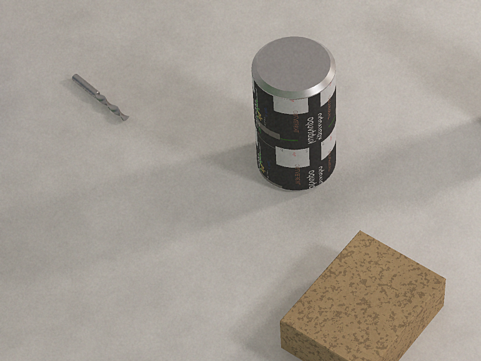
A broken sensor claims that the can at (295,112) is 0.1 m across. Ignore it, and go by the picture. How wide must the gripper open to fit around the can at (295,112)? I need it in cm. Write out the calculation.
Distance from the camera: about 136.5 cm
Opposite edges: (254, 113), (335, 113)
Size in the image = 335 - 254 = 81 px
Focal length: about 1720 px
True size = distance from the camera * size in the image / focal length = 136.5 * 81 / 1720 = 6.4 cm
